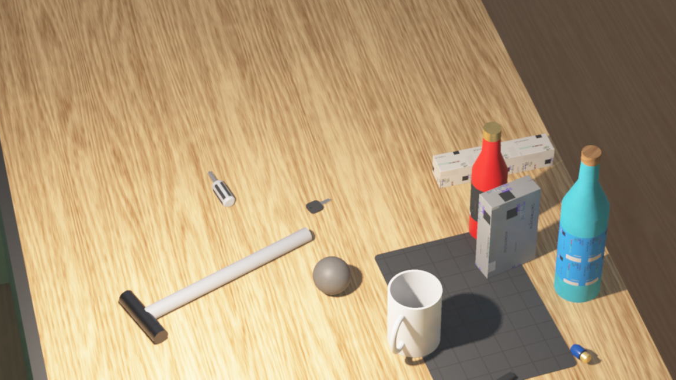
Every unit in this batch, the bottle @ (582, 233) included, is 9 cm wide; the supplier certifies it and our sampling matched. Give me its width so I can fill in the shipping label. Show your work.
True size = 9.0 cm (your figure)
There's nothing to calculate: the width is 9.0 cm.
